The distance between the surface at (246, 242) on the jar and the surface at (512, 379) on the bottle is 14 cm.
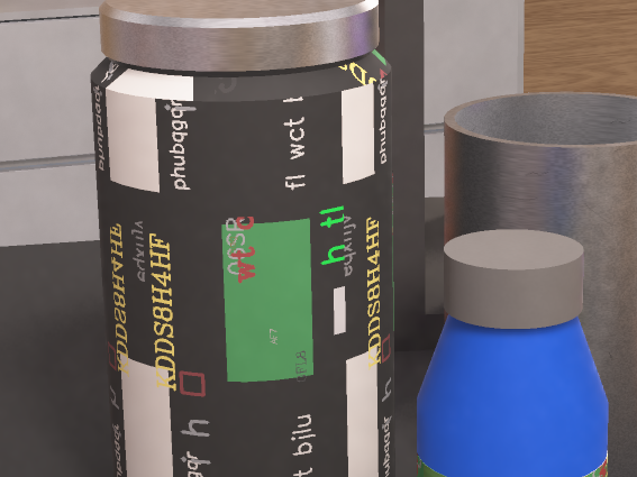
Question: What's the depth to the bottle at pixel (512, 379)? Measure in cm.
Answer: 49.2 cm.

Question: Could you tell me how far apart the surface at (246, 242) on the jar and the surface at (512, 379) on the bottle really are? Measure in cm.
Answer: 14 cm.

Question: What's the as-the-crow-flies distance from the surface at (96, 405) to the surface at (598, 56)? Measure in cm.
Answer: 335.1 cm.

